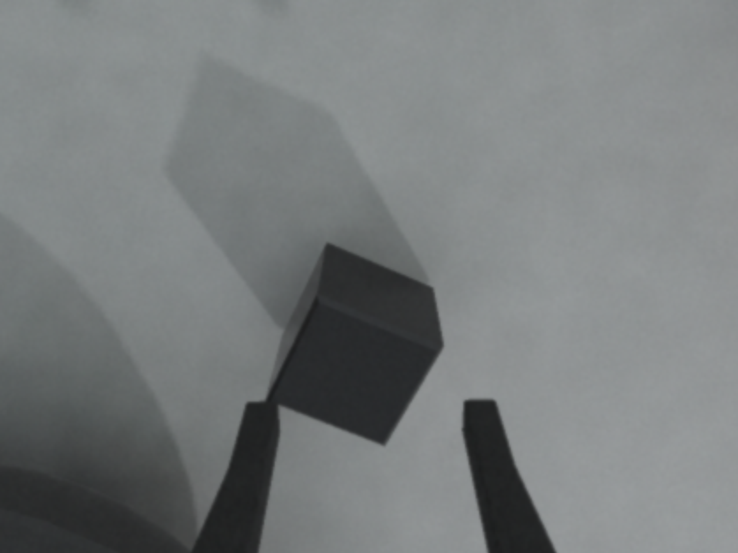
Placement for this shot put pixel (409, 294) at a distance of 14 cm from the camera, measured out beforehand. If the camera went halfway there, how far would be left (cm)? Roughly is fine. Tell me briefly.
It works out to 7 cm.
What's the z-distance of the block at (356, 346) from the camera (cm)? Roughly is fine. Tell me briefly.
That's 13 cm.
